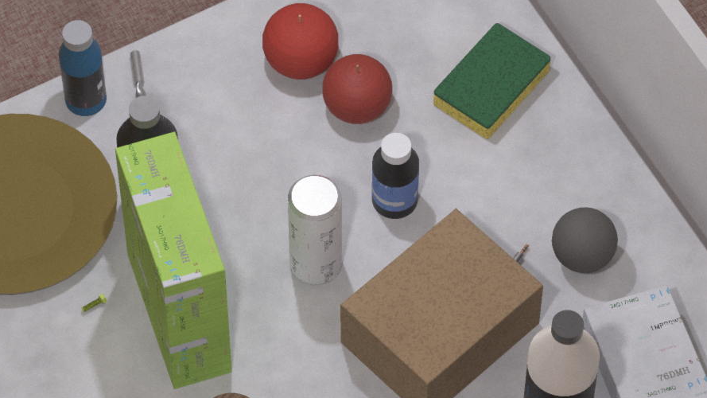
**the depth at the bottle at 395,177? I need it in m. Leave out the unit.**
3.15

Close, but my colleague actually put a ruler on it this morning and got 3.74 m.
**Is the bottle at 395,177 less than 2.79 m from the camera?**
no

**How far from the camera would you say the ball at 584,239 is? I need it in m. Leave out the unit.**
3.72

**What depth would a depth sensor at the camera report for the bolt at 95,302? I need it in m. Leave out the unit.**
3.75

